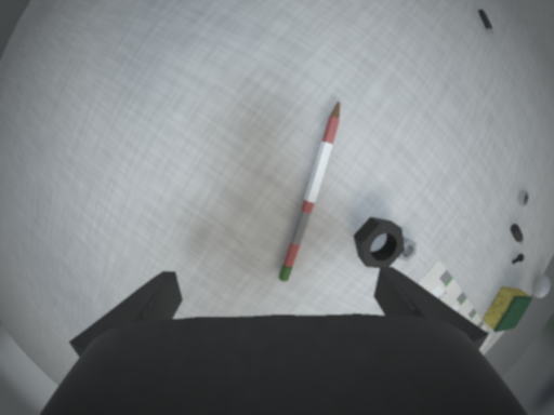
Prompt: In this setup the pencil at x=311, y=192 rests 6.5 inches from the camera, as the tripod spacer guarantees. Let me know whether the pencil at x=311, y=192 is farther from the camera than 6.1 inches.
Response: yes

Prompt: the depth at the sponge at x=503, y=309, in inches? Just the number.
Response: 7.5

